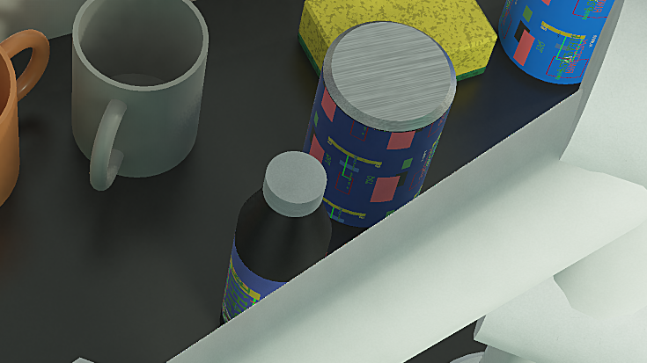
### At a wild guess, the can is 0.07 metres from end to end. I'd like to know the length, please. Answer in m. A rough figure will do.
0.13 metres

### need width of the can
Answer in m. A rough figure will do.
0.07 metres

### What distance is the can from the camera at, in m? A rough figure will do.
0.87 metres

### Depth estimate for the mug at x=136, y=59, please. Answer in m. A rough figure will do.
0.98 metres

